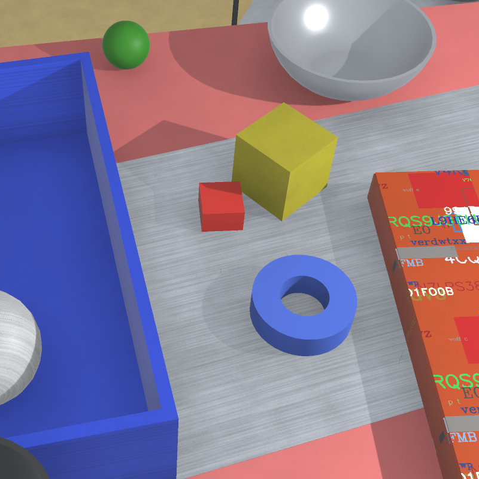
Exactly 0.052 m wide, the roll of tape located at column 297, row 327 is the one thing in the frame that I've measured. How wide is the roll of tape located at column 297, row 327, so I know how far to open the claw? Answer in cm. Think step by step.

Actual size = 5.2 cm (your figure)
Answer: 5.2 cm
